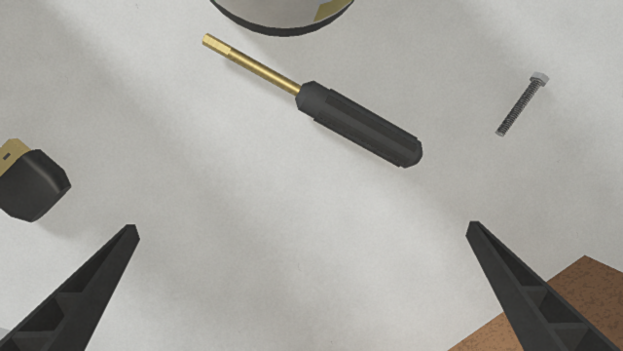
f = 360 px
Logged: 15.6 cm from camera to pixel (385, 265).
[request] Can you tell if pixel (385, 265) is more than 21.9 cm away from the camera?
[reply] no
